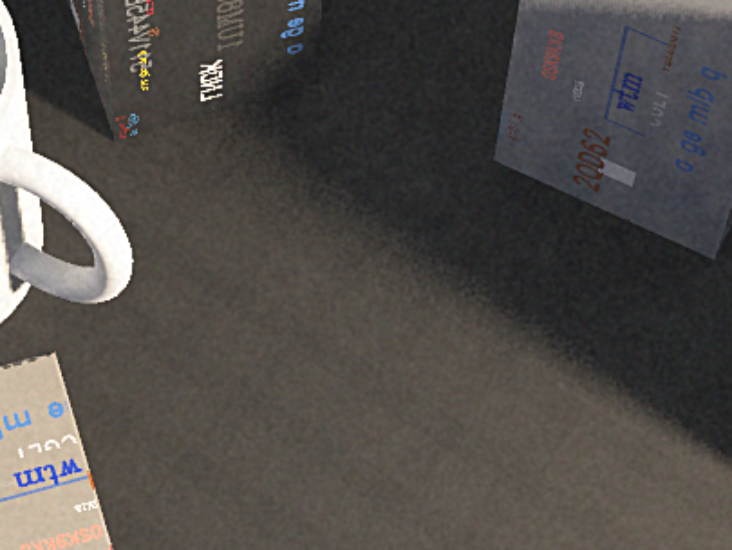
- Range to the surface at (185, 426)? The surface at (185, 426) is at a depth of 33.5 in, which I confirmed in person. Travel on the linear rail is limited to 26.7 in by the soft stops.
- 33.5 in.
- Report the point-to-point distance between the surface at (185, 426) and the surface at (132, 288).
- Approximately 1.8 in.
